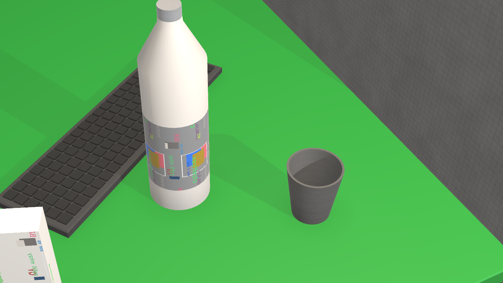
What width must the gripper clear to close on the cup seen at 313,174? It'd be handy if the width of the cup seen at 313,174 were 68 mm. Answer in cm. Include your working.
Depth ≈ 96.2 cm
Edges: (288, 188), (340, 182)
Apparent size = √((340 - 288)² + (188 - 182)²) = 52 px
Focal length ≈ 720 px
Physical size = depth × apparent size / focal length = 96.2 × 52 / 720 = 6.9 cm
